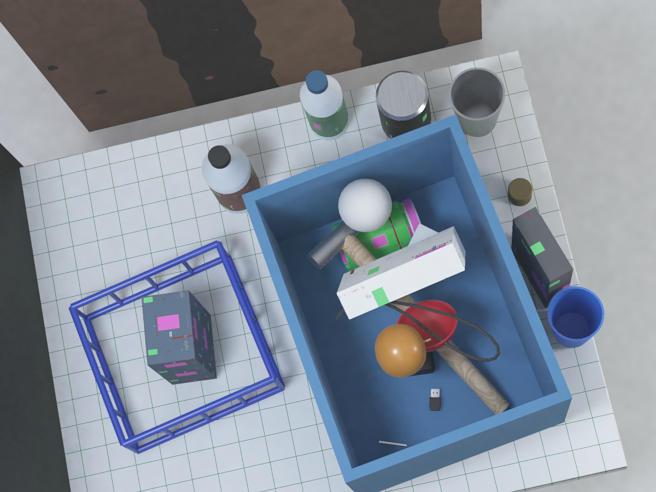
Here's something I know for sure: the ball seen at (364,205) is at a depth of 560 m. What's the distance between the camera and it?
I think there's been a mix-up: it looks like 1.95 m, not 560 m.
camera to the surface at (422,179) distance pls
Its depth is about 2.1 m.
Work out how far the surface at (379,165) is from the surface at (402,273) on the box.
The distance is about 0.18 m.
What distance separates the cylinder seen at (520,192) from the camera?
2.1 m from the camera.
